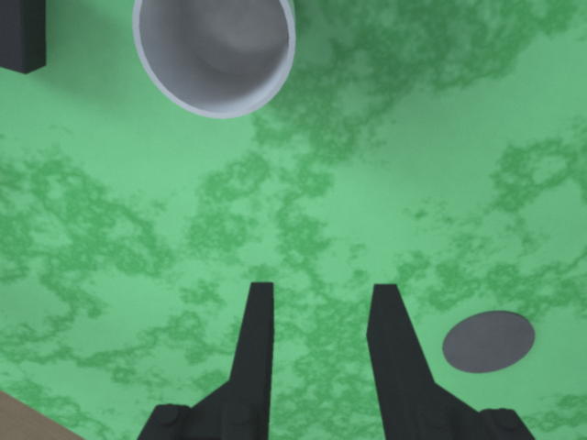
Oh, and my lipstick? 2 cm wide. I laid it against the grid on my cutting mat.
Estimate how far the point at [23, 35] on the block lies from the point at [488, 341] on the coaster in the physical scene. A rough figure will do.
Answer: 47 cm.
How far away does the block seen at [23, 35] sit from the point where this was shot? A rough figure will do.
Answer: 25 cm.
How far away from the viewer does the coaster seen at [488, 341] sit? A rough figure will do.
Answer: 42 cm.
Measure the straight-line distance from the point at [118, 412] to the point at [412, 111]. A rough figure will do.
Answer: 47 cm.
